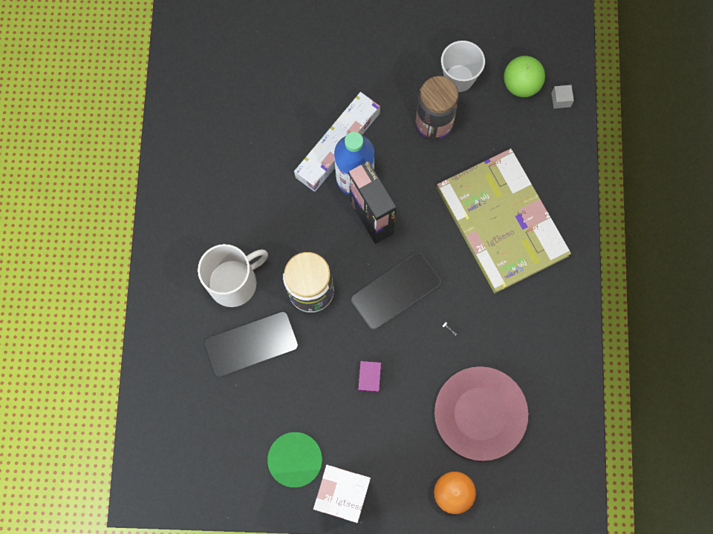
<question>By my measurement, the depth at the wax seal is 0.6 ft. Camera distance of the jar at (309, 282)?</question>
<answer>The jar at (309, 282) sits about 5.3 ft away.</answer>
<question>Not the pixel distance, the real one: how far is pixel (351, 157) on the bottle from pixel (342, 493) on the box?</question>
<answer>About 1.8 ft, straight-line.</answer>
